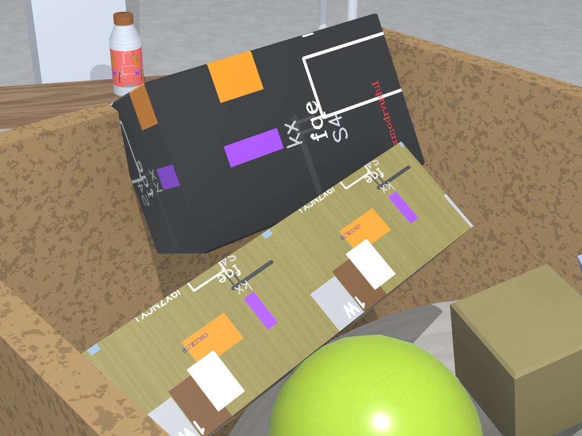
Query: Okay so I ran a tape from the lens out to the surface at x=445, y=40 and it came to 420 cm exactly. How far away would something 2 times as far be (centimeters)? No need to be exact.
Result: 840 cm
